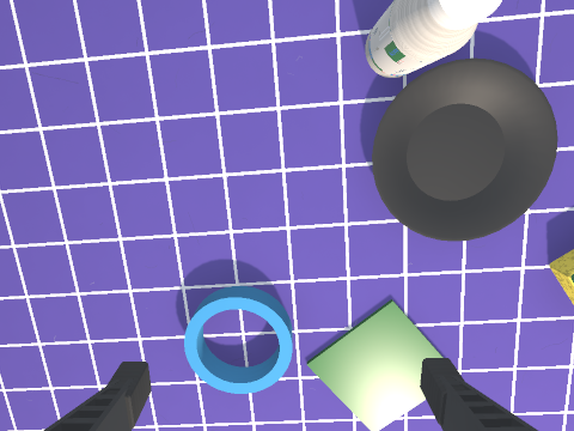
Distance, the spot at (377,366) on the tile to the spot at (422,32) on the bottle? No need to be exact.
11 inches
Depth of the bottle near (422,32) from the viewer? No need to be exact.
8 inches
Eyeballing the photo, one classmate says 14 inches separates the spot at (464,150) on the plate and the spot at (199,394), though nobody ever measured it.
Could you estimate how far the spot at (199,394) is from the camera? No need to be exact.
15 inches
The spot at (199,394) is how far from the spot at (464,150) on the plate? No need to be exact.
13 inches
